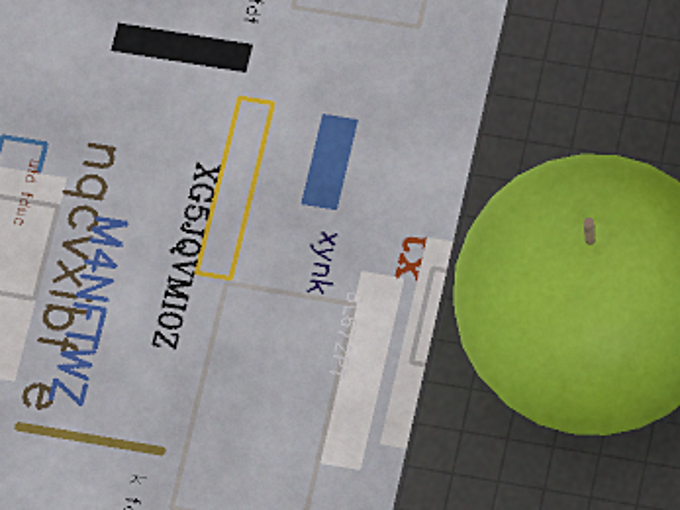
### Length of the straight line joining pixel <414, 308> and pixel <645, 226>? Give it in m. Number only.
1.08

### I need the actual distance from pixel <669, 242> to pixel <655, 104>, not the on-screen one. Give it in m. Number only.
0.09

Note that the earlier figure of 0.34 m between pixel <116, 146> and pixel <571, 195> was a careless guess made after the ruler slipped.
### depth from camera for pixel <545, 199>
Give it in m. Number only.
1.29

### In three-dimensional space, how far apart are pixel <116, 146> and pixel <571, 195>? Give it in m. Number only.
1.13

